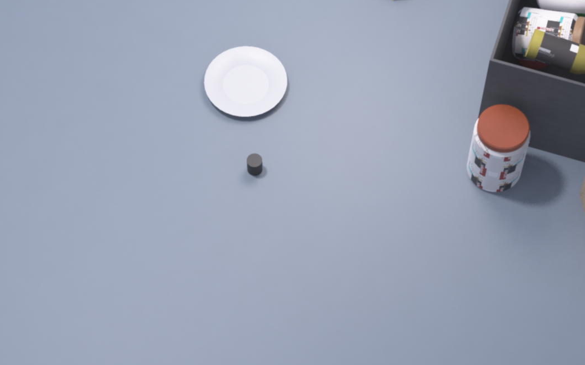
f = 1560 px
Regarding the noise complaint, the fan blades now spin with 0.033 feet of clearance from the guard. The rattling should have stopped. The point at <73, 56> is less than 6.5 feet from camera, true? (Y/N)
N
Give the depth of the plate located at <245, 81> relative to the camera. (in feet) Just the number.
8.7
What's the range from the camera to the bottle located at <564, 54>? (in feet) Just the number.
8.1
